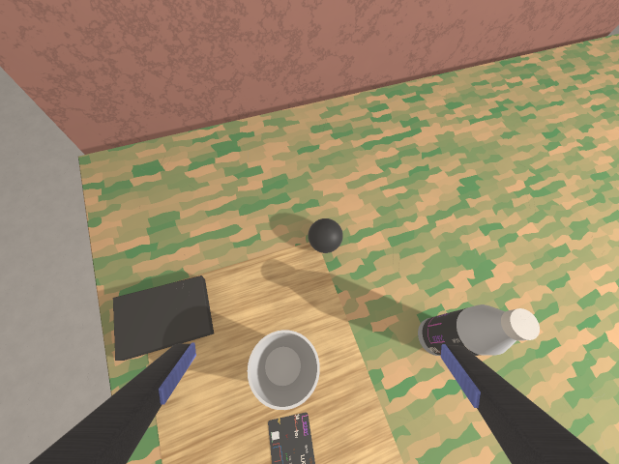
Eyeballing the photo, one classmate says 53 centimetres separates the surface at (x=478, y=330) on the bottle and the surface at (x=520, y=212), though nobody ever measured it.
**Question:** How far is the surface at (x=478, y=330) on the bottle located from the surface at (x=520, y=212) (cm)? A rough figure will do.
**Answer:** 36

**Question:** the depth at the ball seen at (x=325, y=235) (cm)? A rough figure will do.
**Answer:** 43

